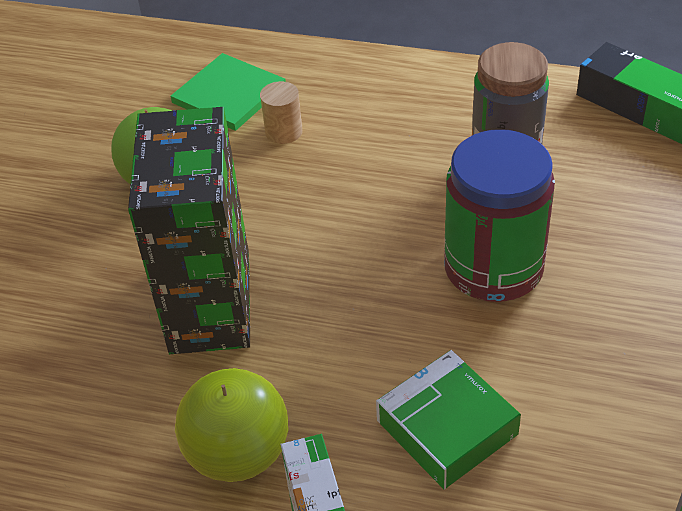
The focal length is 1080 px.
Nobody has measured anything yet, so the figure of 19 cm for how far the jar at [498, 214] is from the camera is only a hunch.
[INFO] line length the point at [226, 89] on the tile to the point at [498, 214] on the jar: 38 cm
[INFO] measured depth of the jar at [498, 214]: 80 cm
